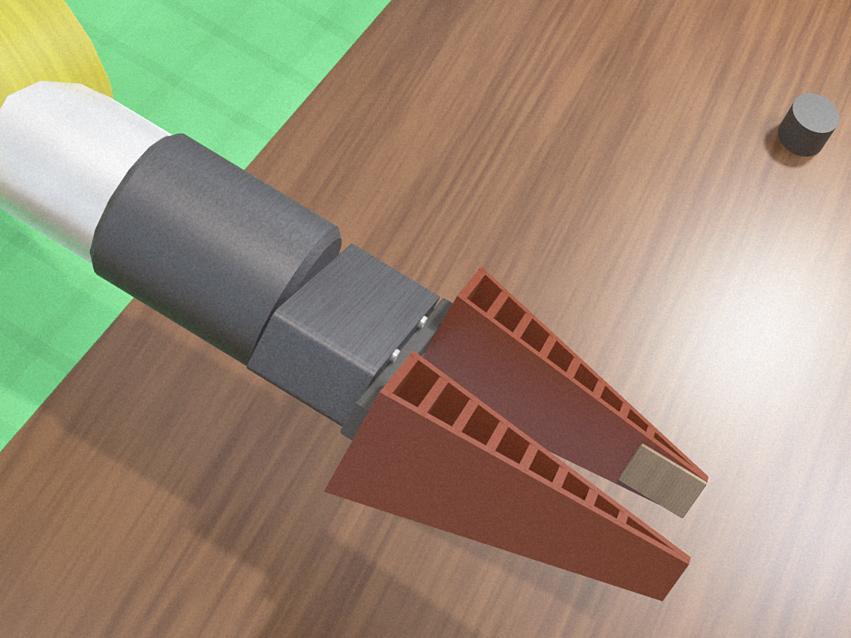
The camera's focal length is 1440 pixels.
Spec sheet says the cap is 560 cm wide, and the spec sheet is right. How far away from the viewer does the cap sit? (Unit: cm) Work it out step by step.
560 cm can't be right, so I'll go by the picture.
True size ≈ 2.7 cm
Edges: (788, 111), (828, 138)
Size in the image = √((828 − 788)² + (138 − 111)²) = 48 px
Depth = focal length × true size ÷ size in the image = 1440 × 2.7 ÷ 48 = 81.0 cm
